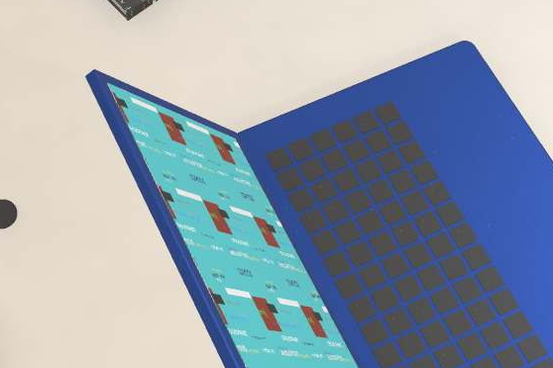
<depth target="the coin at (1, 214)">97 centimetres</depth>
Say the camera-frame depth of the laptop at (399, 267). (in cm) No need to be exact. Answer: Depth: 95 centimetres.
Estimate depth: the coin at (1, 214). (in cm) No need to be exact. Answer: No need to estimate: it's 97 centimetres.
